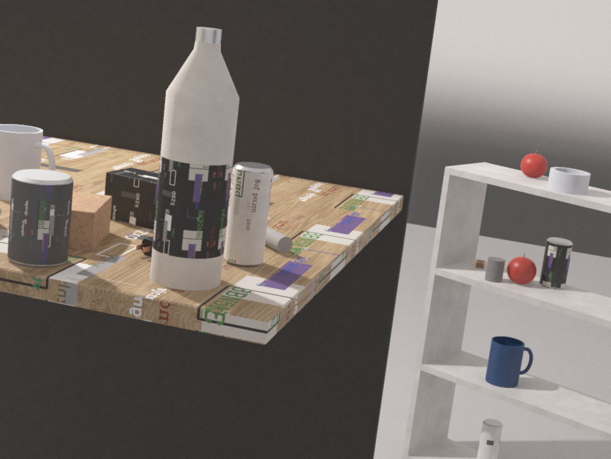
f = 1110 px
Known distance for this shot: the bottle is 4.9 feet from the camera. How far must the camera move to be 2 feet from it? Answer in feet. 2.9 feet
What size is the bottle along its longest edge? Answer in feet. 1.2 feet
